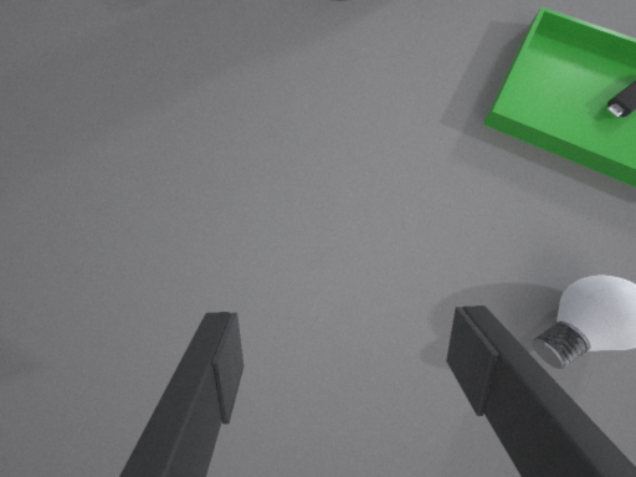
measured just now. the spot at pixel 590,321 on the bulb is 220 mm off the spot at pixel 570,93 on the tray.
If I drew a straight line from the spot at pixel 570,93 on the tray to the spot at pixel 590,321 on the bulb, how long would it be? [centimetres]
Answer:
22 cm.
